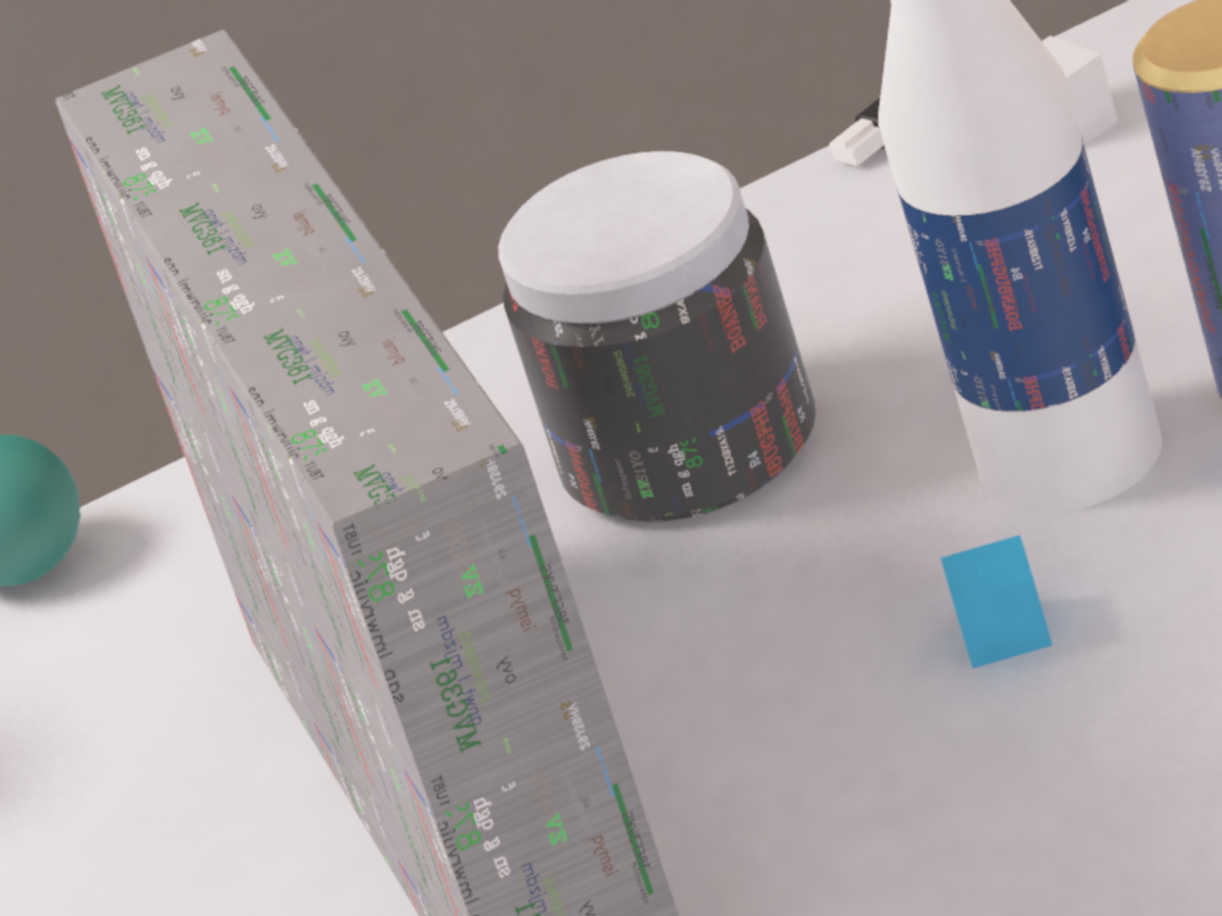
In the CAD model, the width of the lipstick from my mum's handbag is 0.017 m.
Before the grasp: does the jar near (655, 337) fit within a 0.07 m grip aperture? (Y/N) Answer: N
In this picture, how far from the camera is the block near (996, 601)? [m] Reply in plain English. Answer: It's roughly 2.11 m from the lens.
